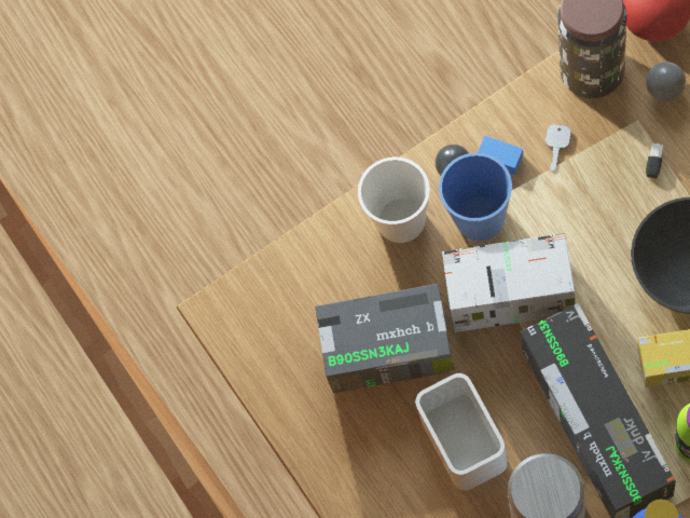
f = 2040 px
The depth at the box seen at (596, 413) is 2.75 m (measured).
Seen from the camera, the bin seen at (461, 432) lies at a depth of 2.86 m.
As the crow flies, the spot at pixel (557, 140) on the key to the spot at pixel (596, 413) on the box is 0.45 m.
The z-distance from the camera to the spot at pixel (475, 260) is 2.83 m.
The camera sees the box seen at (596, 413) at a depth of 2.75 m.
